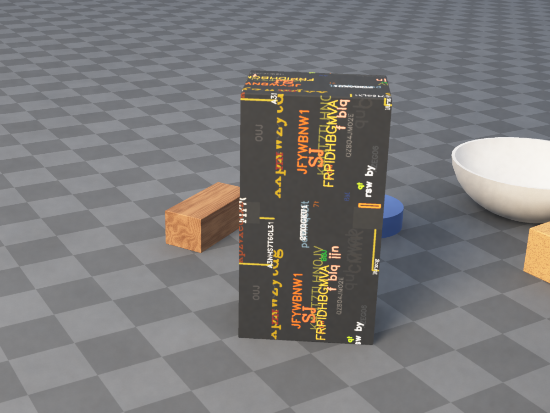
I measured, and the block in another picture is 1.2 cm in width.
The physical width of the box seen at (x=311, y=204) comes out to 9.2 cm.
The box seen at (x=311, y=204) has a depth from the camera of 54 cm.
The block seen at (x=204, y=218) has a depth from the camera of 69.7 cm.
